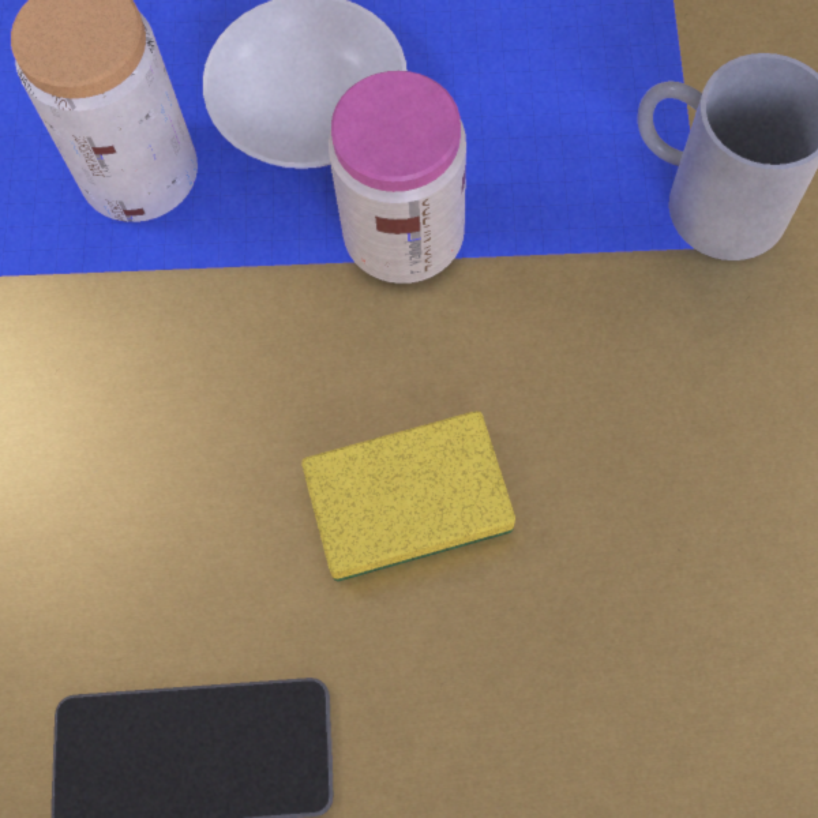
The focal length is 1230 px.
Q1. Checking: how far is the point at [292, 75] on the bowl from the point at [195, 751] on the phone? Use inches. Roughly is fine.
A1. 18 inches

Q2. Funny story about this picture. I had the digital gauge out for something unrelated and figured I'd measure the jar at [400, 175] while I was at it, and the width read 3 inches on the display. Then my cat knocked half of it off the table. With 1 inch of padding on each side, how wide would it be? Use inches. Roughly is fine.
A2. 5 inches

